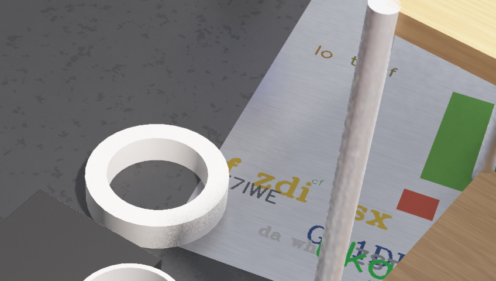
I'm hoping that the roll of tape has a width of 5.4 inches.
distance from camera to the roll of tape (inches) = 28.8
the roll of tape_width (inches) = 4.1
